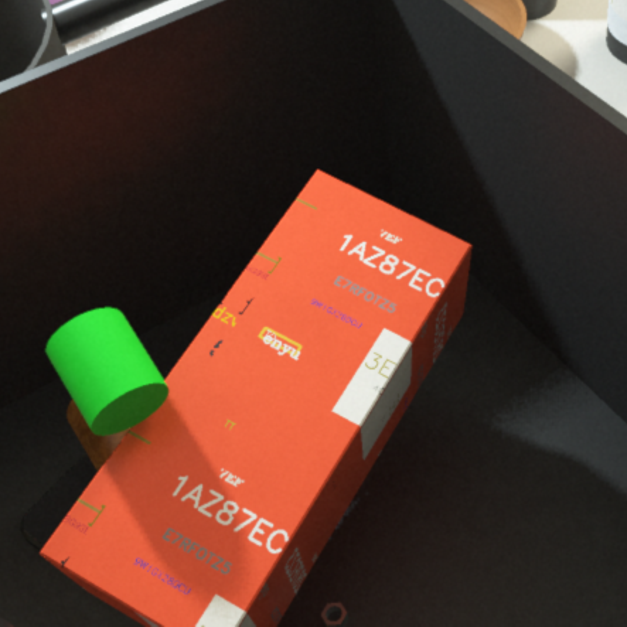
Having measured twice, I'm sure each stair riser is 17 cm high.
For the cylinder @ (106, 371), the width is 2.9 cm.
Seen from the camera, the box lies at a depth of 38.3 cm.
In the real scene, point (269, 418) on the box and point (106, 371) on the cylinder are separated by 6 cm, point to point.
